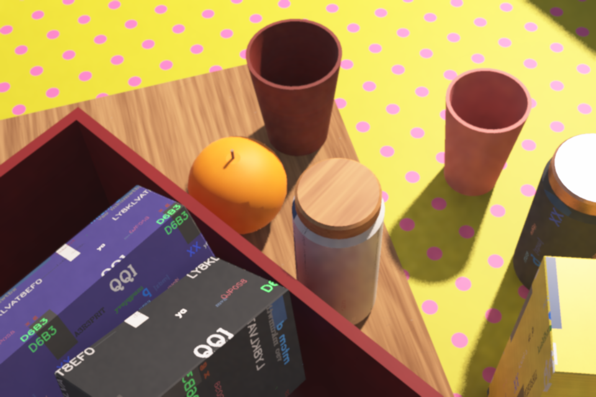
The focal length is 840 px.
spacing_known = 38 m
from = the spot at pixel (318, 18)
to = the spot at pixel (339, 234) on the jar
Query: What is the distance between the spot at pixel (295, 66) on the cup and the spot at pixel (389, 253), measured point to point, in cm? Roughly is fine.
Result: 19 cm
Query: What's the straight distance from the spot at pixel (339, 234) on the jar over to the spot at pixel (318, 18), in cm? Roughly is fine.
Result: I think there's been a mix-up: it looks like 38 cm, not 38 m.
